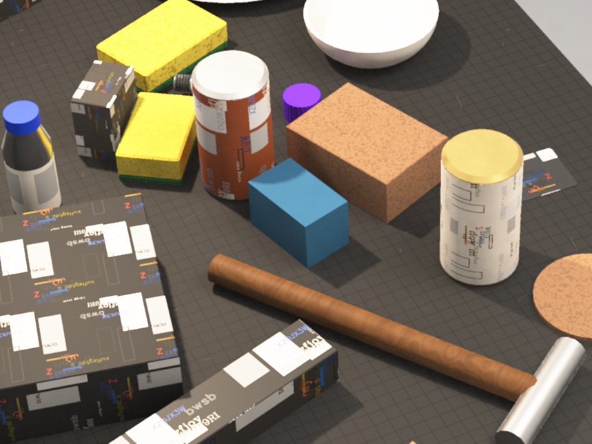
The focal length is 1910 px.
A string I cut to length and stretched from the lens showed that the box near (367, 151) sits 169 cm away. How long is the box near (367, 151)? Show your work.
Depth ≈ 169.0 cm (as stated)
Opposite edges: (304, 113), (431, 188)
Span in pixels = √((431 − 304)² + (188 − 113)²) = 147 px
True span = depth × span in pixels / focal length = 169.0 × 147 / 1910 = 13.0 cm
